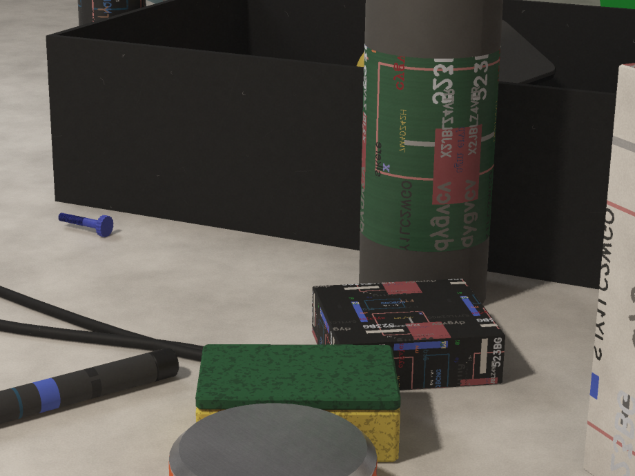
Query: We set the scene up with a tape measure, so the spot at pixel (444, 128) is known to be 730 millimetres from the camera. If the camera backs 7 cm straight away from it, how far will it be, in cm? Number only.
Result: 80
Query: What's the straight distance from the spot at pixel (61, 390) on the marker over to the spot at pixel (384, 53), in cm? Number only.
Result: 25.2
